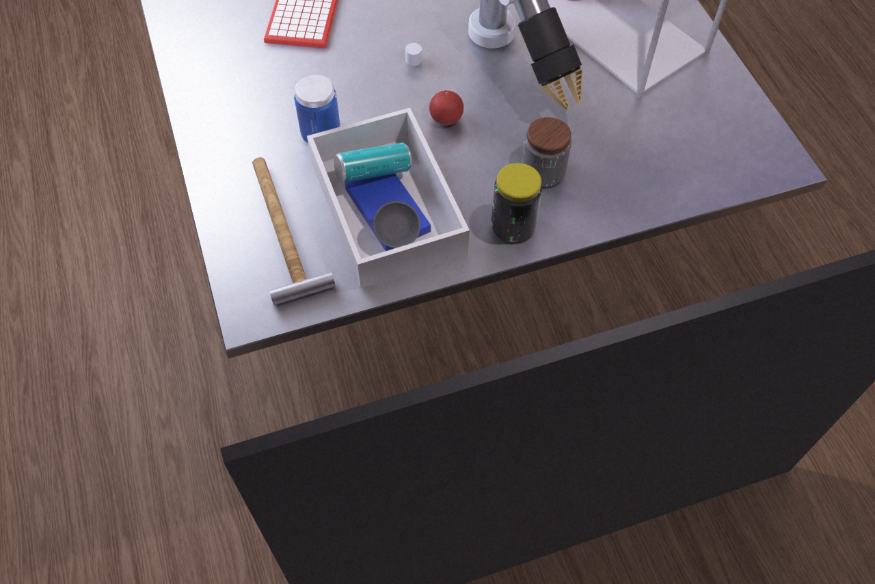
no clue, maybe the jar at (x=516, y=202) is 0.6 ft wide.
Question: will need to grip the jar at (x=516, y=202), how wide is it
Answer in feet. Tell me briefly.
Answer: I'd estimate 0.3 ft.

